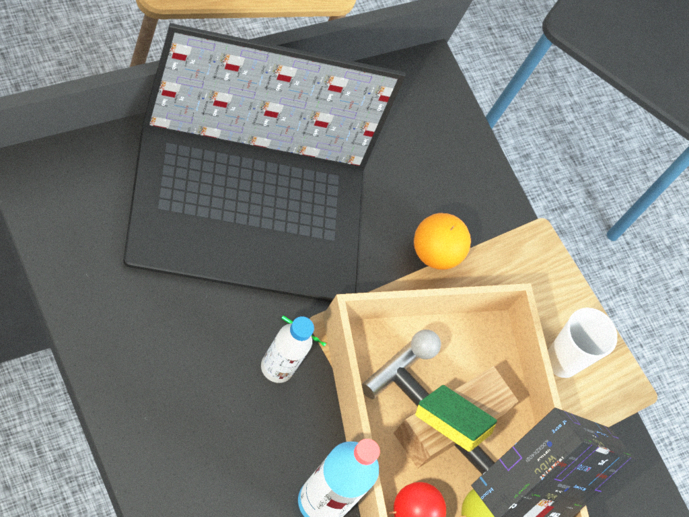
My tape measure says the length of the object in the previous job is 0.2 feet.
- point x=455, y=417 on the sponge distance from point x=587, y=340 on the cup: 0.9 feet
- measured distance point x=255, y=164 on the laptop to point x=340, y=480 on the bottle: 1.8 feet
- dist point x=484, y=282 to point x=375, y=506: 1.4 feet
